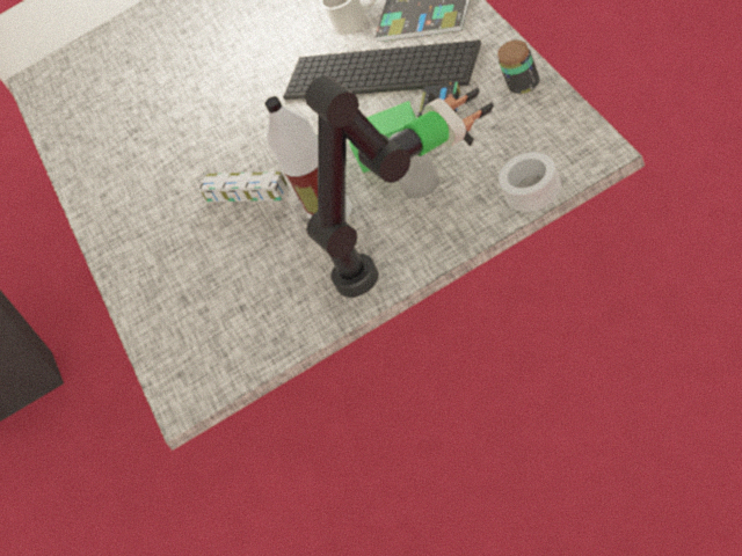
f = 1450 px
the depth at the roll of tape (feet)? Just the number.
8.8
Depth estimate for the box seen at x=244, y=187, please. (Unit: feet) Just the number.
9.8
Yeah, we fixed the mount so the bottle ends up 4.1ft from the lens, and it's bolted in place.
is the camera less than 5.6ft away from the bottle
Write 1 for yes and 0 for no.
1
